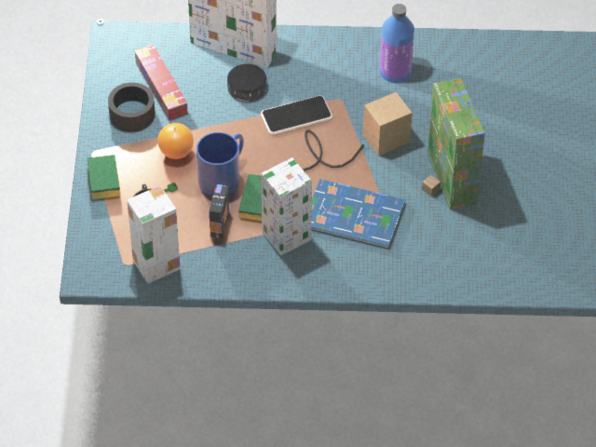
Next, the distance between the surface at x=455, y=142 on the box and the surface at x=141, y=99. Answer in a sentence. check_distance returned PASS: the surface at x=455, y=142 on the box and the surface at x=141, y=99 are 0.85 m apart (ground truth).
The Euclidean distance from the surface at x=455, y=142 on the box to the surface at x=141, y=99 measures 0.85 m.
